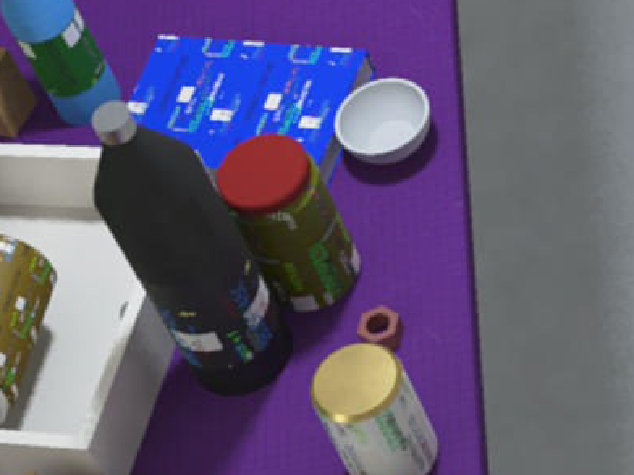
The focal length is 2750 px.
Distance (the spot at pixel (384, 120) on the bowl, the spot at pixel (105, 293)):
0.3 metres
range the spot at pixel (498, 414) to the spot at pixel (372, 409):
1.2 metres
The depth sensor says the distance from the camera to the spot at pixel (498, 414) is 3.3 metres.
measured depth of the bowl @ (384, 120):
2.4 metres
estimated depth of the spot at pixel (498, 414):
3.3 metres
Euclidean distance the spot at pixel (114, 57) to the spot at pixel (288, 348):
0.4 metres
